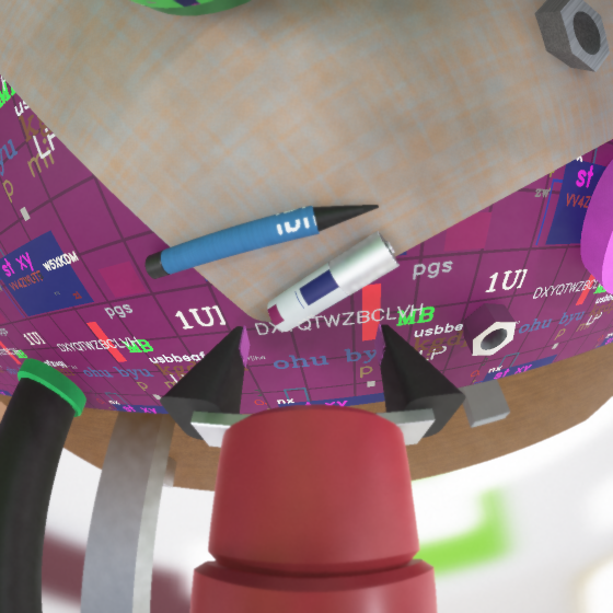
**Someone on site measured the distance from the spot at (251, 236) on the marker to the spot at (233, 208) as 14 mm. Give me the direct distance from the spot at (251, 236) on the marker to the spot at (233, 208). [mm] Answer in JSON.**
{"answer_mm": 14}

